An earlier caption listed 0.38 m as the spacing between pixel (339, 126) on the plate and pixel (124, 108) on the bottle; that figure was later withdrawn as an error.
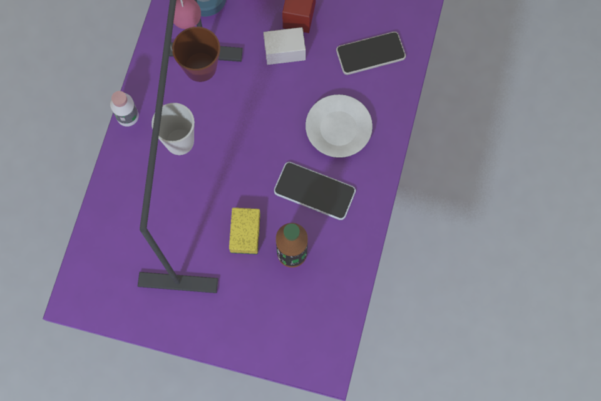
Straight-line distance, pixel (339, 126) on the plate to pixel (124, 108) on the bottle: 0.45 m.
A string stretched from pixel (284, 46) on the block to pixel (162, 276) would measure 0.55 m.
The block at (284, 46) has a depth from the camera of 1.97 m.
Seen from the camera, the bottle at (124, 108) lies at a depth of 1.9 m.
